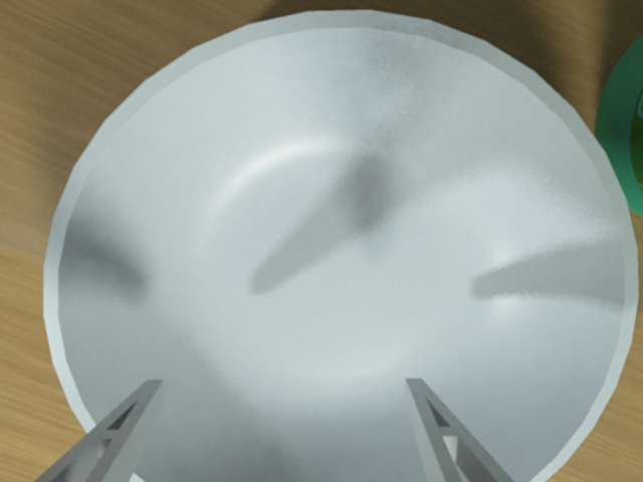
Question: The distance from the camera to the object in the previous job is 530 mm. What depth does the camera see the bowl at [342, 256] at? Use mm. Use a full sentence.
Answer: The camera depth at the bowl at [342, 256] is 130 mm.

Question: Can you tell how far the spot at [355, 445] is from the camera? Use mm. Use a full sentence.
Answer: The camera sees the spot at [355, 445] at a depth of 140 mm.

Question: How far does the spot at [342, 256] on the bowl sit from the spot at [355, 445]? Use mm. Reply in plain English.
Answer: Straight-line distance, the spot at [342, 256] on the bowl to the spot at [355, 445]: 54 mm.

